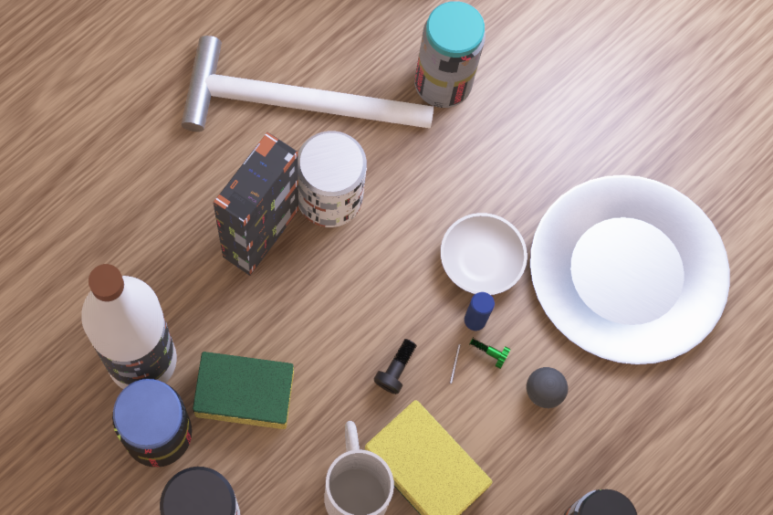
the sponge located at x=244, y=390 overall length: 0.1 m
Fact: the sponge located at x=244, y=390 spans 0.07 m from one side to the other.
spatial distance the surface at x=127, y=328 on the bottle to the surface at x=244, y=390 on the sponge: 0.21 m
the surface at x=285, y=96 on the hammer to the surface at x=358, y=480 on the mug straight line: 0.45 m
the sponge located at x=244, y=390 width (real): 0.07 m
